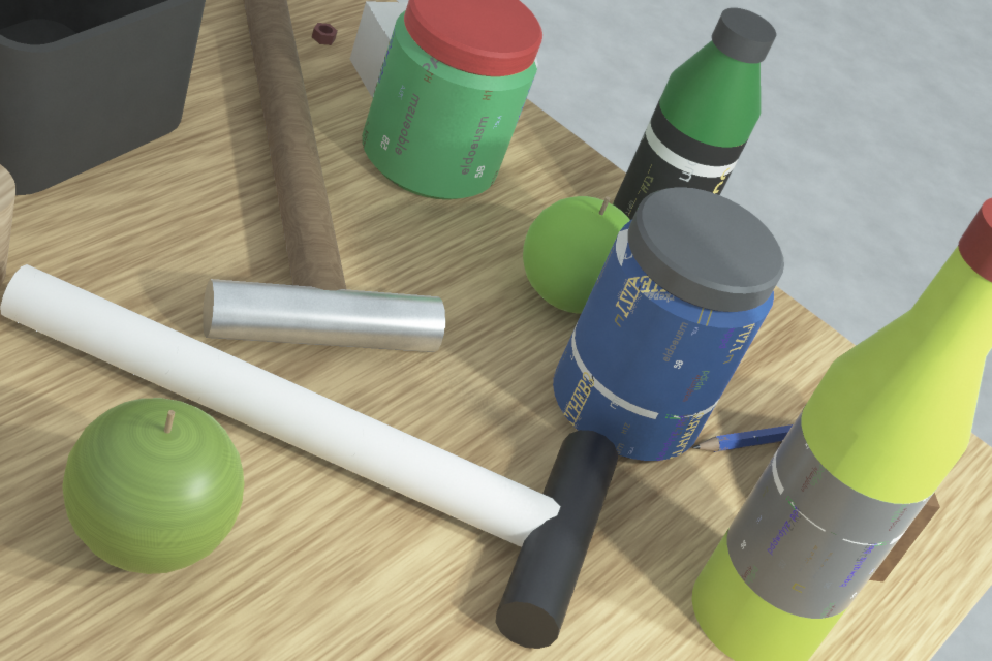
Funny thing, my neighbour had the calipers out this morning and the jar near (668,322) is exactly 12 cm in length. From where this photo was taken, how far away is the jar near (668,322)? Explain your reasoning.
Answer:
Physical span ≈ 12.0 cm, as given
Edge pixels: (602, 434), (733, 202)
Span in the image = √((733 - 602)² + (434 - 202)²) = 266 px
Focal length ≈ 1530 px
Depth = focal length × physical span / span in the image = 1530 × 12.0 / 266 = 69.0 cm
